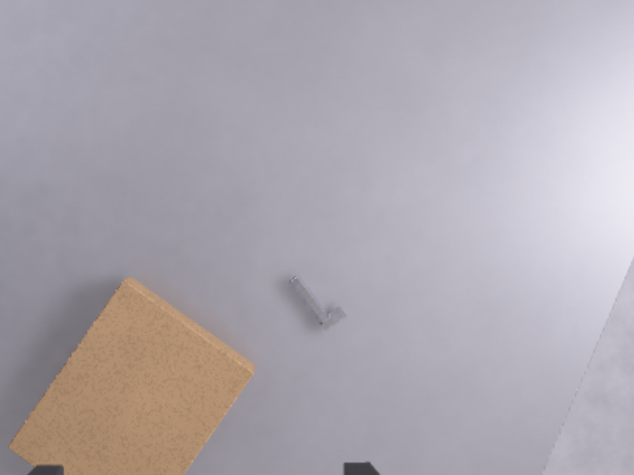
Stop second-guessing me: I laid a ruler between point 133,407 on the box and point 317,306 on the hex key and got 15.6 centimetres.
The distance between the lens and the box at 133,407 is 42.1 centimetres.
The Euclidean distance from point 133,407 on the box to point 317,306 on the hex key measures 15.6 centimetres.
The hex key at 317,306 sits 45.3 centimetres from the camera.
